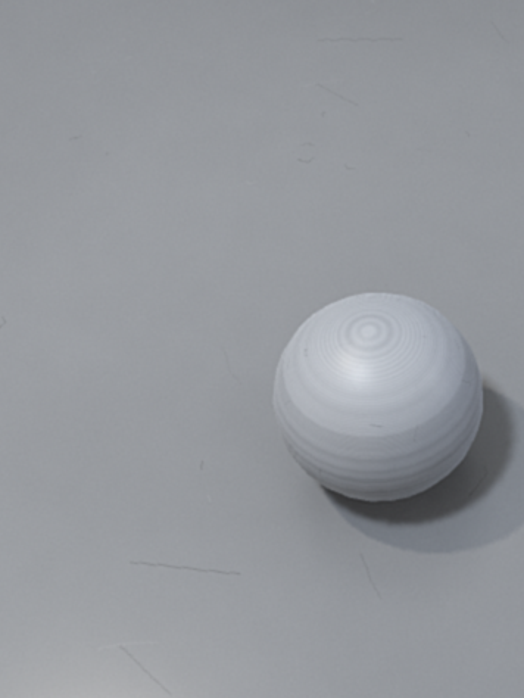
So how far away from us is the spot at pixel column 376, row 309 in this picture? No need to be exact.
I'd estimate 10 in.

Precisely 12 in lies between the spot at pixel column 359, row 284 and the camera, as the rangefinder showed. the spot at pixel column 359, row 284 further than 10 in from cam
yes

